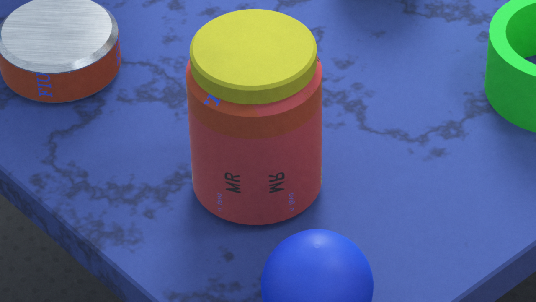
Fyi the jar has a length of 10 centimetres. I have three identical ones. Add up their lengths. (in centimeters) That would be 30 centimetres.
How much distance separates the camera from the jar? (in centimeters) It's 76 centimetres away.
